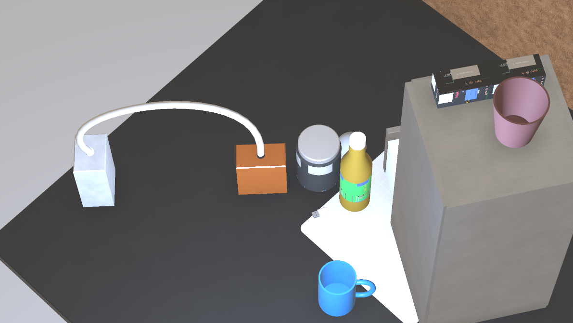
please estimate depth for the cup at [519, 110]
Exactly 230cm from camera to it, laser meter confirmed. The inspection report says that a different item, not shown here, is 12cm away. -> 230cm
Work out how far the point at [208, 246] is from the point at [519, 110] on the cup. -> Roughly 74cm
